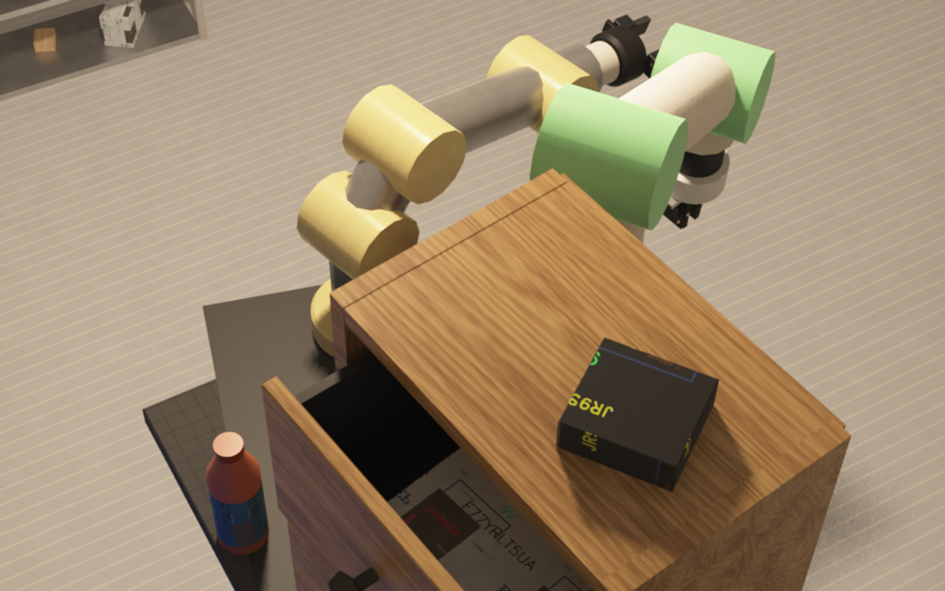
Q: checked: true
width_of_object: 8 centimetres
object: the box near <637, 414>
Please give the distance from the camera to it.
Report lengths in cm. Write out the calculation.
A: Real size = 8.0 cm (from the question)
Opposite edges: (575, 389), (698, 436)
Size in pixels = sqrt((698 - 575)^2 + (436 - 389)^2) = 132 px
Focal length: about 1660 px
Depth = focal length * real size / size in pixels = 1660 * 8.0 / 132 = 100.6 cm
